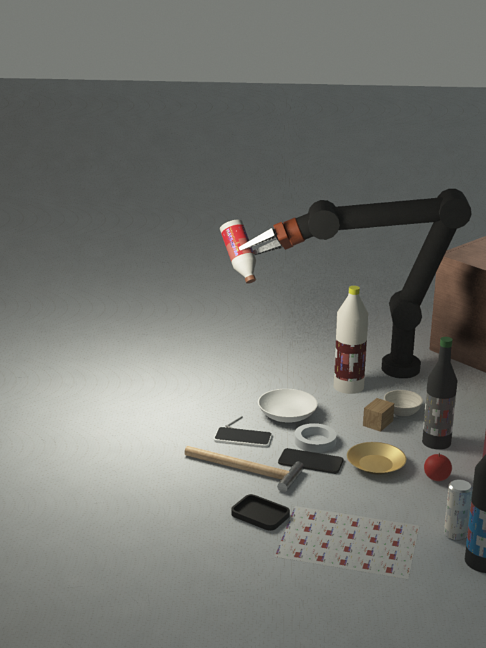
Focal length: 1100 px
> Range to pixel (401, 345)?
~3.2 m.
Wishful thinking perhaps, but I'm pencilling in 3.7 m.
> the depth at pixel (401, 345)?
~3.2 m.
